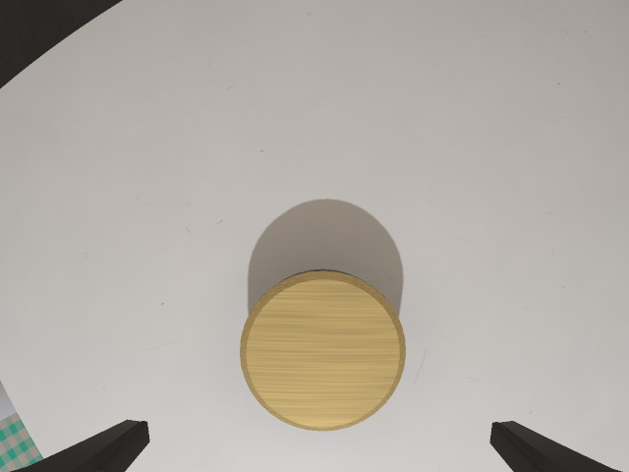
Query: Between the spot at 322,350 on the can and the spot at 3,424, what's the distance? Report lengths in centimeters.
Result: 58.4 cm
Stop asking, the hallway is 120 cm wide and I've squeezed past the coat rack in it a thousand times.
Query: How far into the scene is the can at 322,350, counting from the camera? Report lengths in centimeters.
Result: 20.7 cm
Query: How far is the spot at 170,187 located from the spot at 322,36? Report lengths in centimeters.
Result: 13.3 cm
